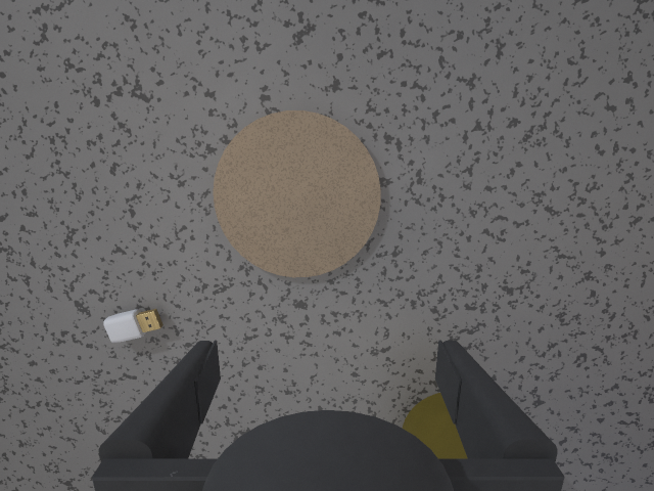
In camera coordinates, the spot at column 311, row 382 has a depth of 26.6 centimeters.
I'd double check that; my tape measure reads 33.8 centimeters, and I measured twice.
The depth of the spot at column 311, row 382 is 33.8 centimeters.
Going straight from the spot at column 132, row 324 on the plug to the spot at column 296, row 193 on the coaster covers 16.3 centimeters.
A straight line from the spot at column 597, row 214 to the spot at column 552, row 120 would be 7.9 centimeters long.
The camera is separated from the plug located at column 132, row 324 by 31.1 centimeters.
